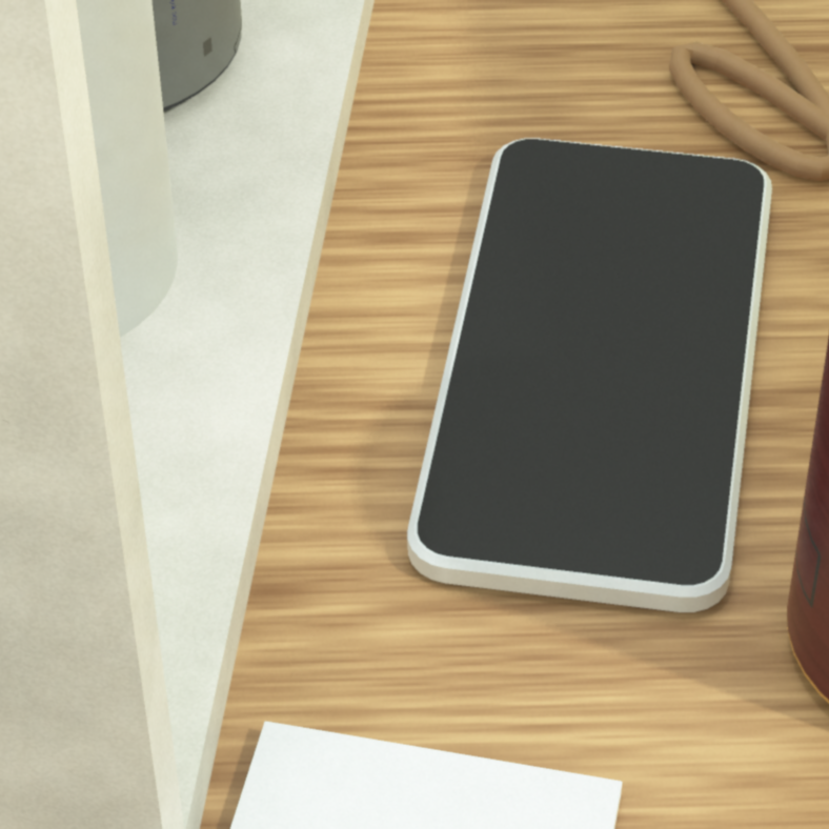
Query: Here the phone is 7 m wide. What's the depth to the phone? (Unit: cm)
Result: around 57 centimetres
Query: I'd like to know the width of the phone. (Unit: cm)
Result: That 7 m doesn't fit this picture. I'd estimate 7 centimetres.
